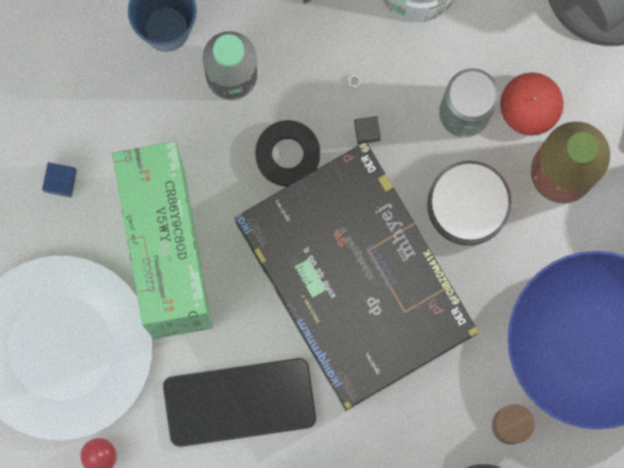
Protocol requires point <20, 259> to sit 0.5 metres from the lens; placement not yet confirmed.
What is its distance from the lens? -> Approximately 2.97 metres.
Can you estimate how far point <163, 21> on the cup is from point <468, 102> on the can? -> Looks like 0.35 metres.
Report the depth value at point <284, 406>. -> It's 2.95 metres away.
